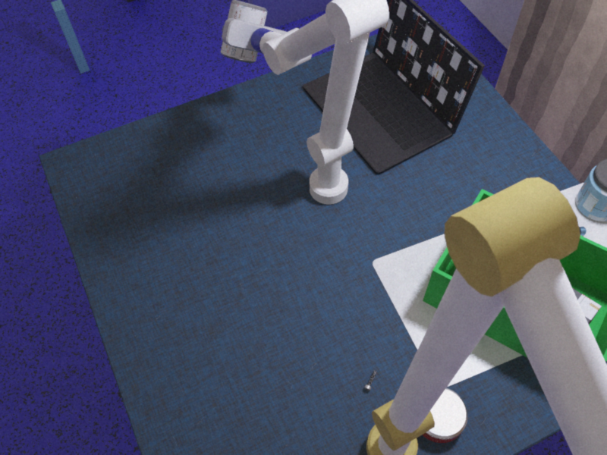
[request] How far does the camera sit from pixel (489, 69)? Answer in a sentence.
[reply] The range from the camera to pixel (489, 69) is 2.449 m.
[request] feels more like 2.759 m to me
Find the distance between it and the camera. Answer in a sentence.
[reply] The z-distance from the camera to pixel (489, 69) is 2.449 m.
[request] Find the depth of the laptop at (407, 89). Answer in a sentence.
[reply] The depth of the laptop at (407, 89) is 1.45 m.
